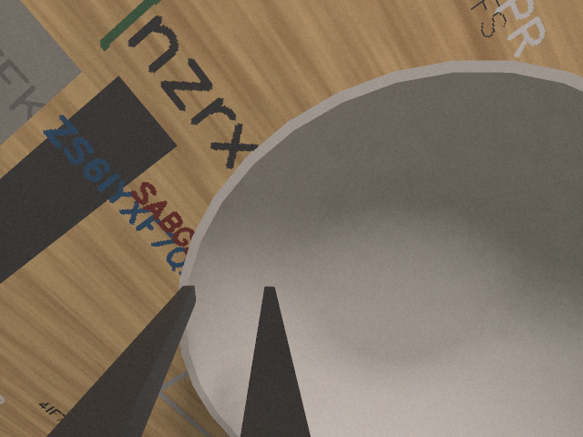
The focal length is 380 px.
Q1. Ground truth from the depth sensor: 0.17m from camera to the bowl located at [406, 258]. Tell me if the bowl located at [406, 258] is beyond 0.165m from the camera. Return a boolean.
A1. True

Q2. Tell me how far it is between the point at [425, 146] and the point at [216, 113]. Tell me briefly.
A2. It comes to 0.082m.

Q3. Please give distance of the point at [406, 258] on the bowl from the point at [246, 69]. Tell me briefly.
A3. It comes to 0.104m.

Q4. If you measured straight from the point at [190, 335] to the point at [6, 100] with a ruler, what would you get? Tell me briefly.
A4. I get 0.115m.

